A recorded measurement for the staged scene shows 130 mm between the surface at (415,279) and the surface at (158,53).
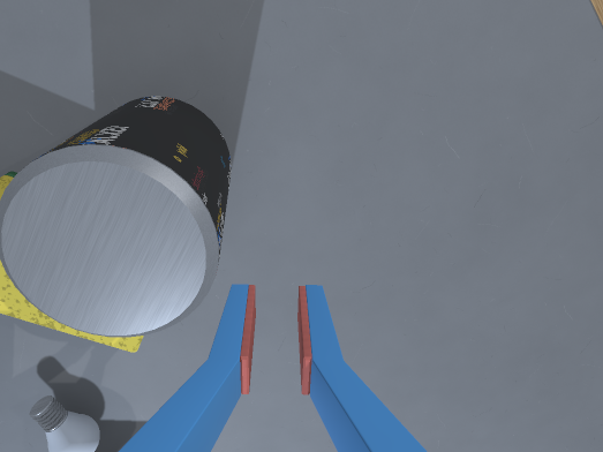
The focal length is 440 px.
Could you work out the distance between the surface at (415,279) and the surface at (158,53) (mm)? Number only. 130
